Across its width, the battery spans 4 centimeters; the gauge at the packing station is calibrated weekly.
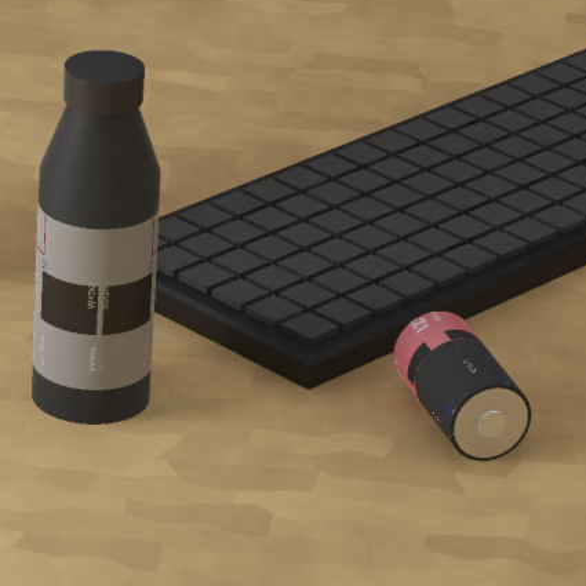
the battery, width 4 centimeters.
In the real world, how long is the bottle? 18 centimeters.
